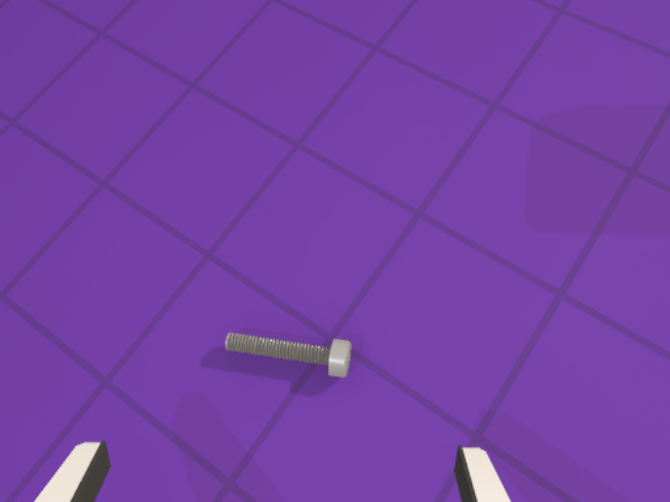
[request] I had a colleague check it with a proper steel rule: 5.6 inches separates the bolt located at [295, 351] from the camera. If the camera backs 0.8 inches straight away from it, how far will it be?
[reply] 6.4 inches
